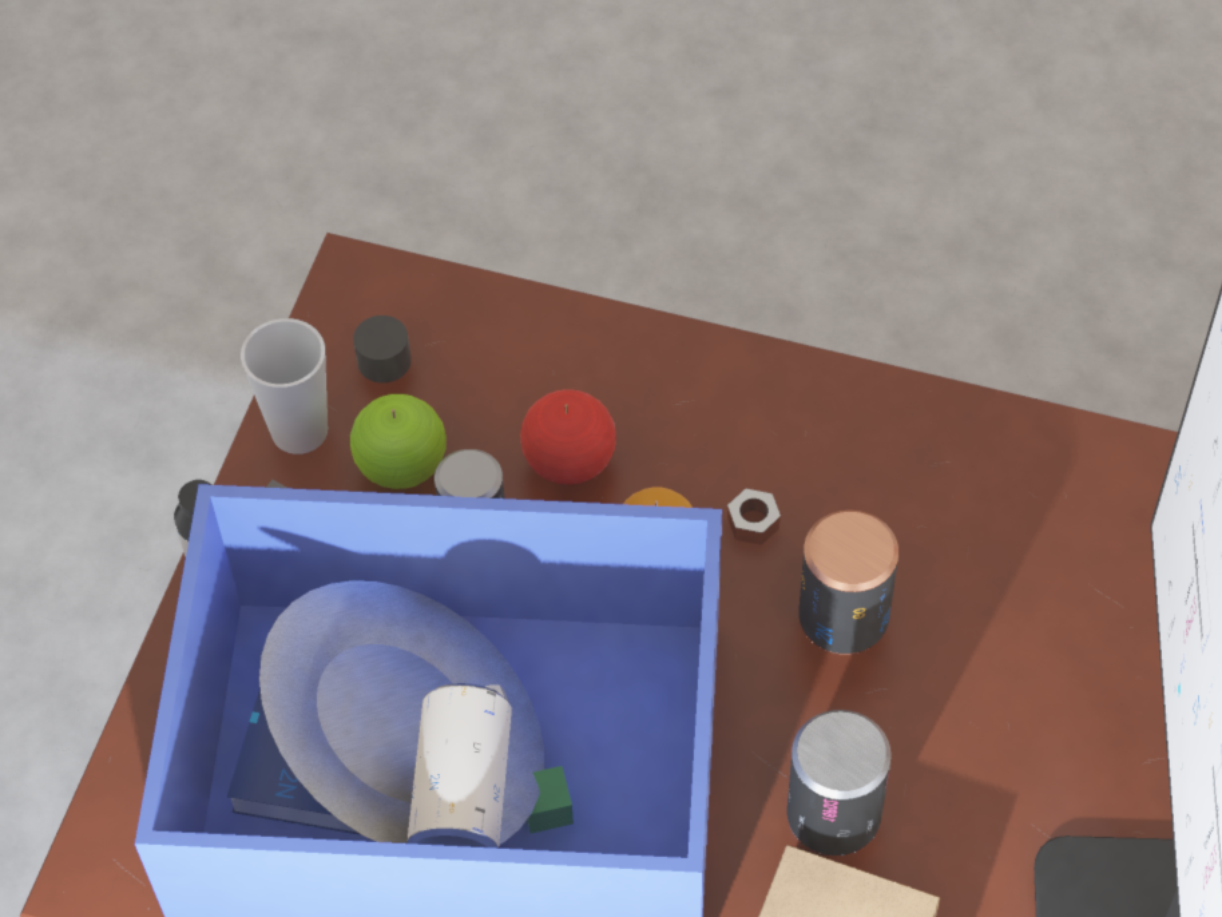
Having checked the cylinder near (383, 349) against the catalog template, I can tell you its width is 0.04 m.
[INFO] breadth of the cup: 0.05 m.
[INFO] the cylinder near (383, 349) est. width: 0.04 m.
